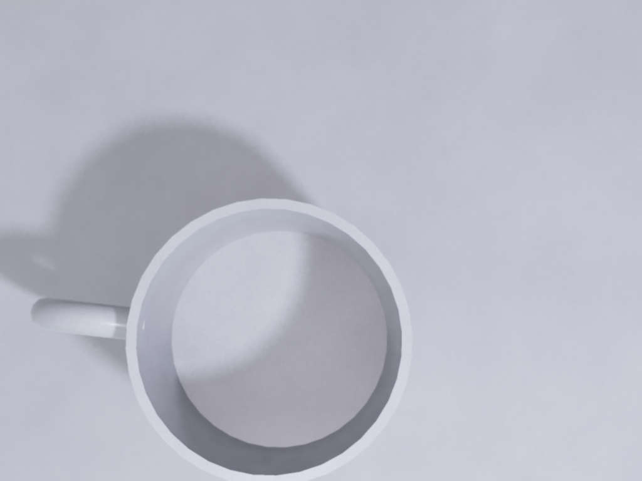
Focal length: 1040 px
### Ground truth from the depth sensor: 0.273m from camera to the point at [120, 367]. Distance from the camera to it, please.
0.273m

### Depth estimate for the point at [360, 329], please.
approx. 0.271m

